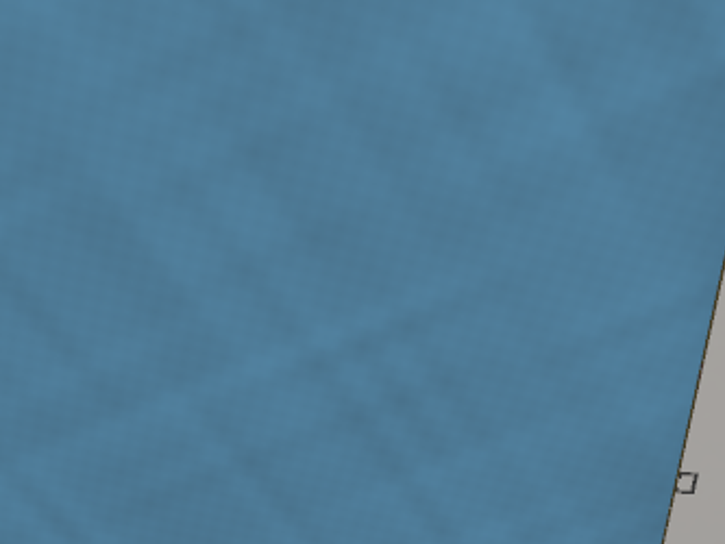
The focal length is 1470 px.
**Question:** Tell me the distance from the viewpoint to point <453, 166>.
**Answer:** about 3.4 inches

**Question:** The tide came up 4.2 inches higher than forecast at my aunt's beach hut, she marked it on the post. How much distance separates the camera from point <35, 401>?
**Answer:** about 3.9 inches

